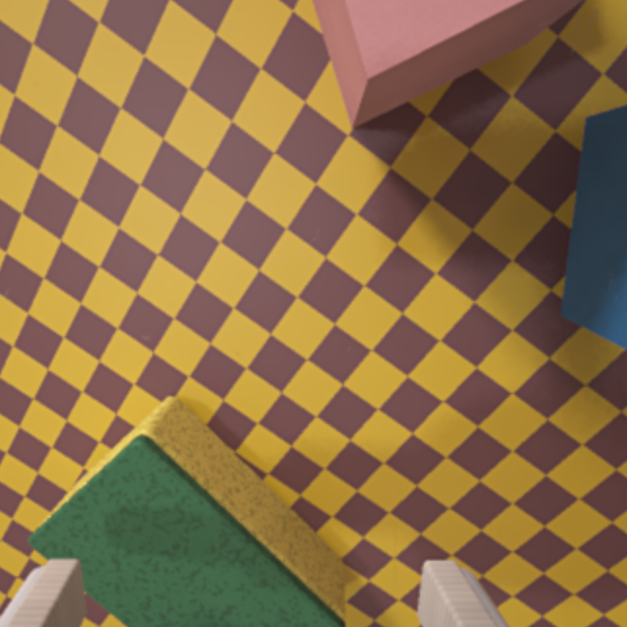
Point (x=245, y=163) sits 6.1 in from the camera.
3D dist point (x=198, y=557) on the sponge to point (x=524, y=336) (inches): 4.9
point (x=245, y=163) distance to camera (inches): 6.1
